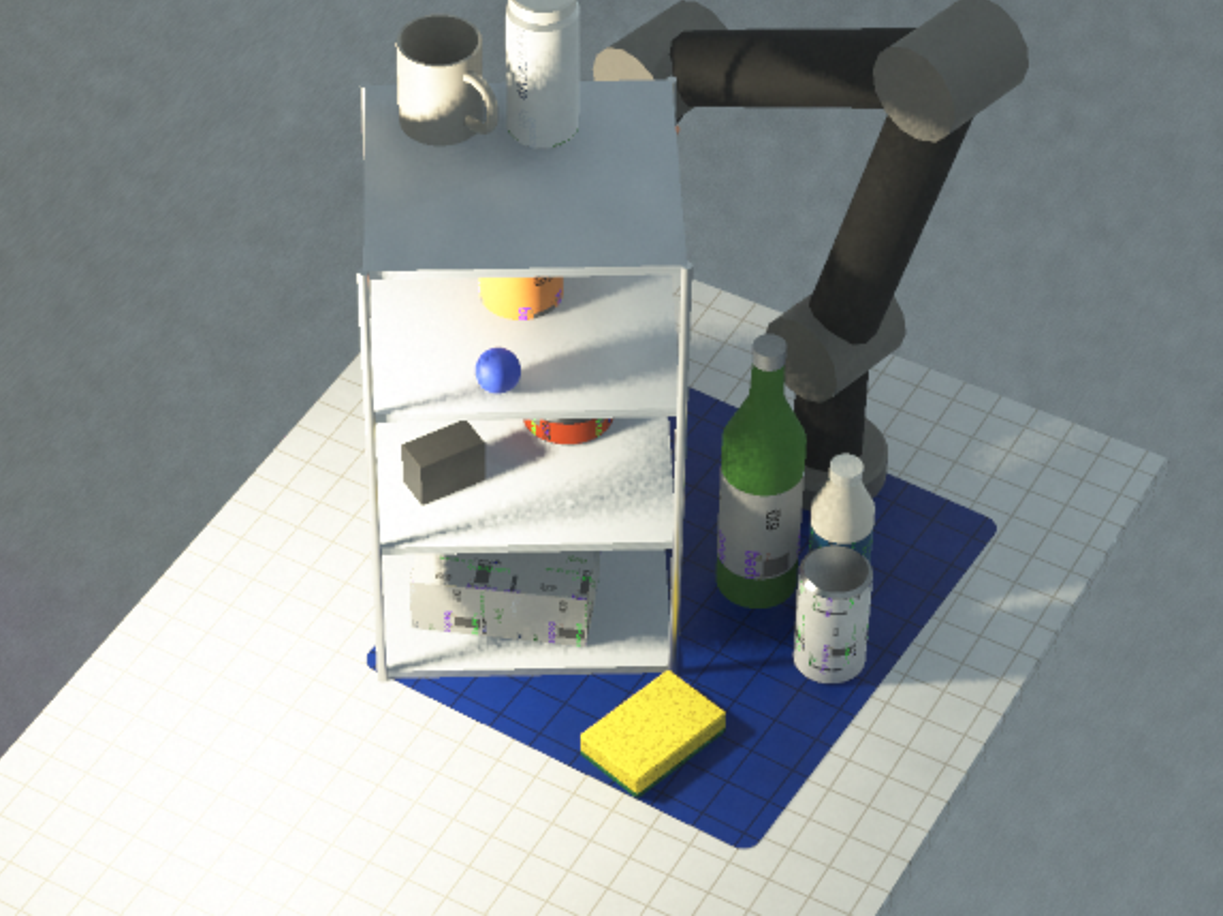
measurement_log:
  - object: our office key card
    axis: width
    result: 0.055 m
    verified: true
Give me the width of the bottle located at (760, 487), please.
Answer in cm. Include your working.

Depth ~ 331.5 cm
Endpoints: (723, 469), (804, 473)
Apparent size = sqrt((804 - 723)**2 + (473 - 469)**2) = 81 px
Focal length ~ 3670 px
Real size = depth * apparent size / focal length = 331.5 * 81 / 3670 = 7.3 cm
